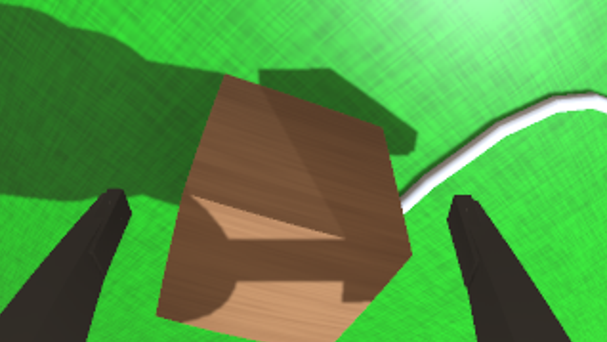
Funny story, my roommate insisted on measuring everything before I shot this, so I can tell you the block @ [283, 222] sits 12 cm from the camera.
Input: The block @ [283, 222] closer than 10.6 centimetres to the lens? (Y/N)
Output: N
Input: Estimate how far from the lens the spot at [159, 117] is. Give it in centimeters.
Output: 18.3 centimetres
